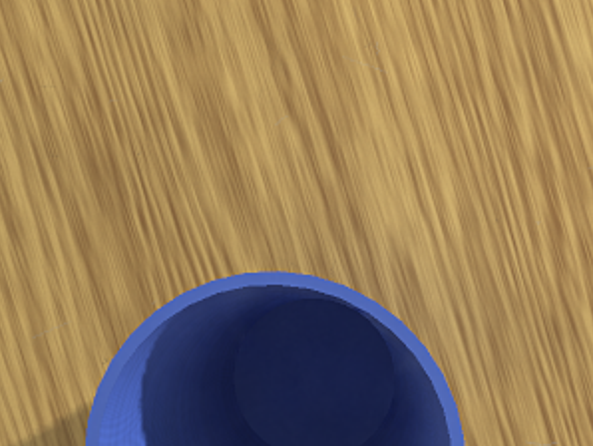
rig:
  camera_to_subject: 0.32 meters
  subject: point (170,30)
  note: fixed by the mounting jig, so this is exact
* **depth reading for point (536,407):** 0.308 meters
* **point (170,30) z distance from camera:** 0.32 meters
